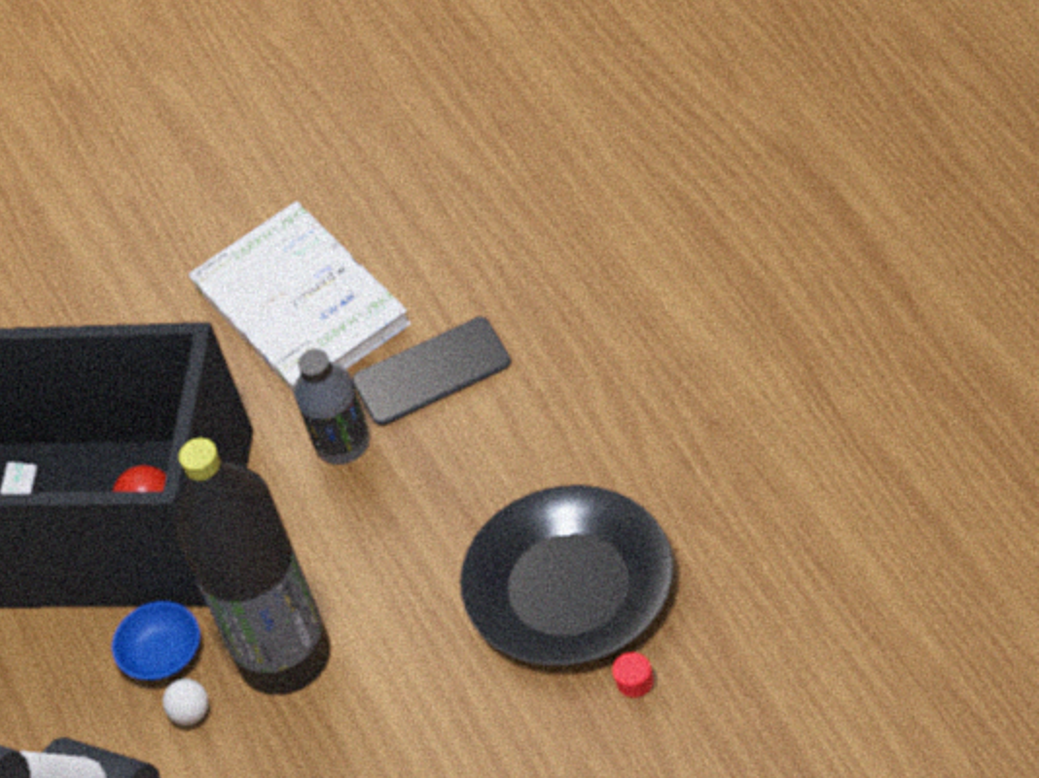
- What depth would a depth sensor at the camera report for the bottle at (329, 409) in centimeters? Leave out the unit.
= 264
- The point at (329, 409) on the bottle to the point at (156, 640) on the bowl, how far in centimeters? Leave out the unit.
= 26
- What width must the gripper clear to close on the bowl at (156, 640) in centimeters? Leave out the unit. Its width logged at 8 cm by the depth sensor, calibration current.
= 8
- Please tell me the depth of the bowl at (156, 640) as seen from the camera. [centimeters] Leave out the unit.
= 274
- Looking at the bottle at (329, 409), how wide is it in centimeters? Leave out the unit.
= 6
